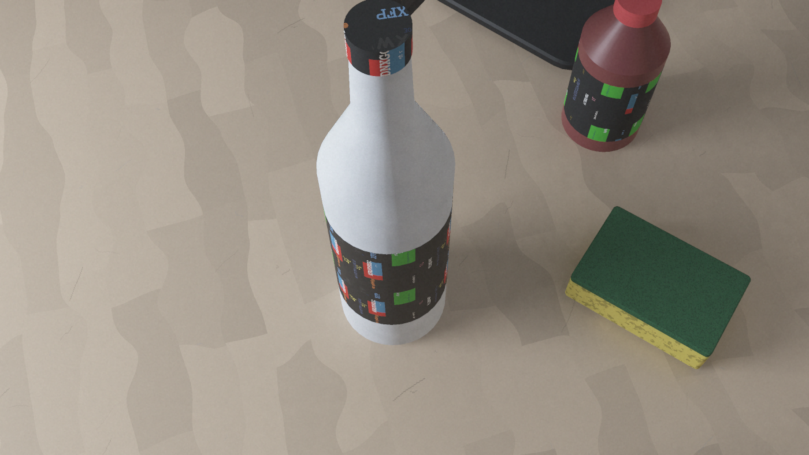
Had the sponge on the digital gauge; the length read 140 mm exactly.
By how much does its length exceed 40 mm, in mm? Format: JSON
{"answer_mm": 100}
